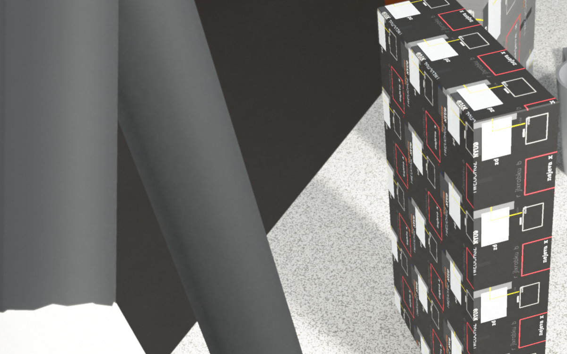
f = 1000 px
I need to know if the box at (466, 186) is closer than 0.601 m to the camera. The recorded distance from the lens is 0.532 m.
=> Yes.
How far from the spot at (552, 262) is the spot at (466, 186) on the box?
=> 0.277 m.
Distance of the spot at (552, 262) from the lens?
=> 0.778 m.
